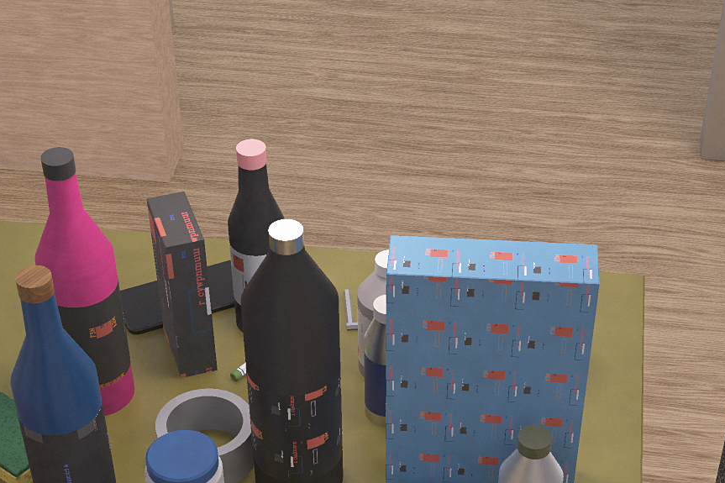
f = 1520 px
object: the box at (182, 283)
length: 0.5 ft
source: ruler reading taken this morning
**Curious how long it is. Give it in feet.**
0.5 ft

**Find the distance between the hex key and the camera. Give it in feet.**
4.3 ft

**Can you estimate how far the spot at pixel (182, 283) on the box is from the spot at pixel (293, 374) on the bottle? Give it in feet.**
0.6 ft

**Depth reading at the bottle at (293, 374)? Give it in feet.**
3.5 ft

